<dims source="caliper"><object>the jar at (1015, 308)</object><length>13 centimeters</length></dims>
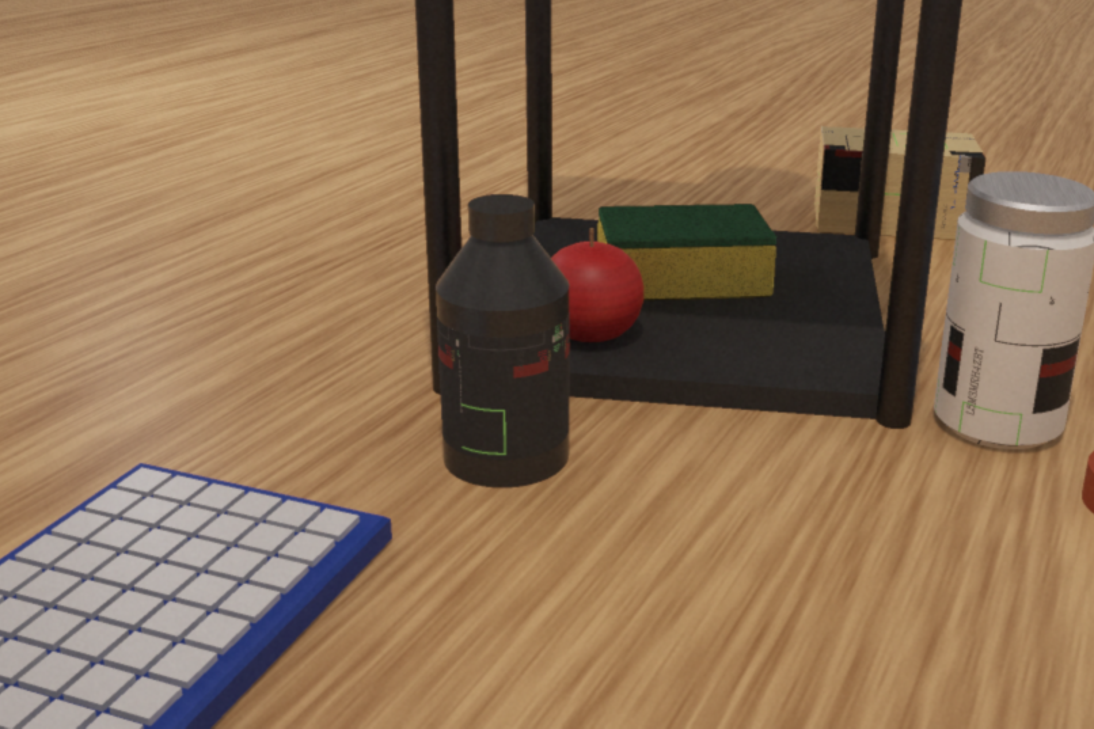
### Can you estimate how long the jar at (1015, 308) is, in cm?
13

